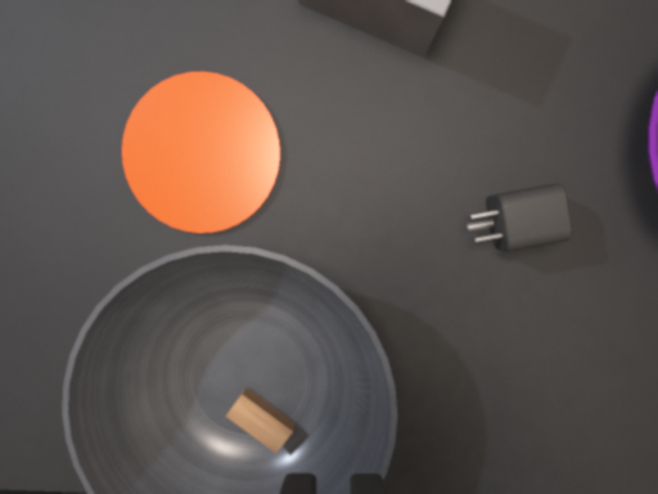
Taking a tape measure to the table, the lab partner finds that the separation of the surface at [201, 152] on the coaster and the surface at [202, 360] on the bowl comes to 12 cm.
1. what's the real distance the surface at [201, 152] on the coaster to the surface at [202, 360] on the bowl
12 cm
